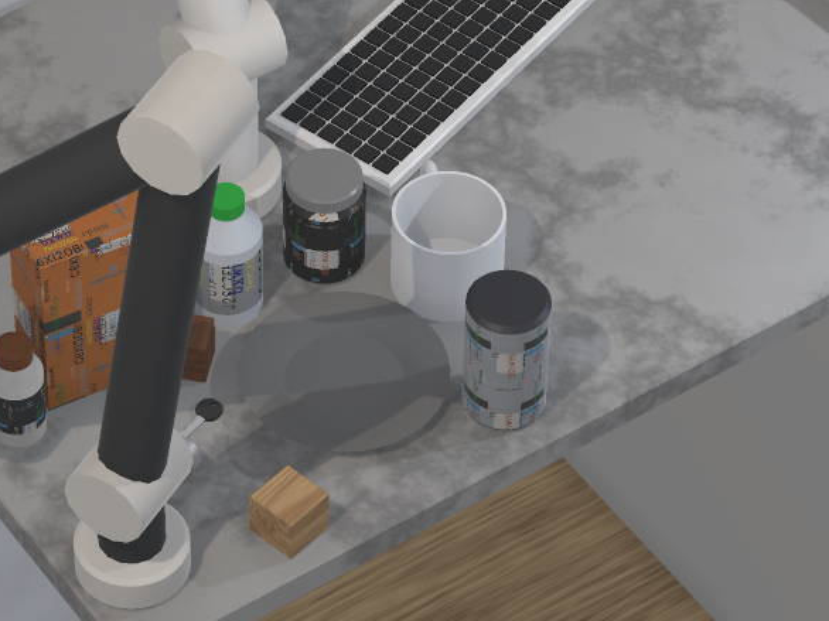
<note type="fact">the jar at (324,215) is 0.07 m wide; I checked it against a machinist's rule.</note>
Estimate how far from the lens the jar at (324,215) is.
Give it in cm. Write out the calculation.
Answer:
Actual size ≈ 7.0 cm, as given
Edges: (283, 216), (365, 216)
Size in the image = 365 − 283 = 82 px
Focal length ≈ 4370 px
Depth = focal length × actual size / size in the image = 4370 × 7.0 / 82 = 373.0 cm
